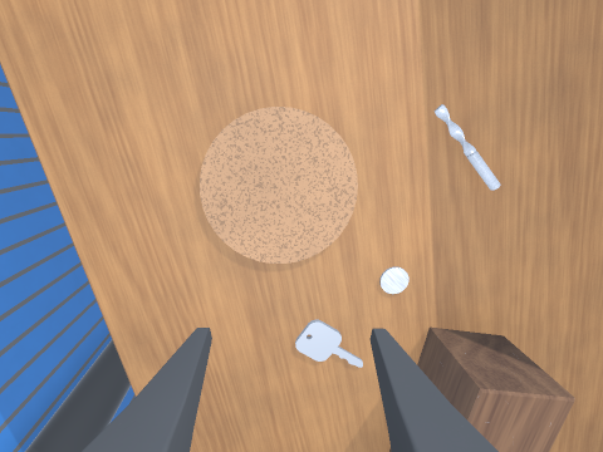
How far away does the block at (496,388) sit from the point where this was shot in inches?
7.2
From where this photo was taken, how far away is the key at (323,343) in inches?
9
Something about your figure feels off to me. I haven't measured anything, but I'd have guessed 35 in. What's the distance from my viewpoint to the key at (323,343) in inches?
9
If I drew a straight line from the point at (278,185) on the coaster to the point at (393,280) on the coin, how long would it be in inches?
4.1
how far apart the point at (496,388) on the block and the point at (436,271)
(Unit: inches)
2.9
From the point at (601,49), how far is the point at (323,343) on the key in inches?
9.8
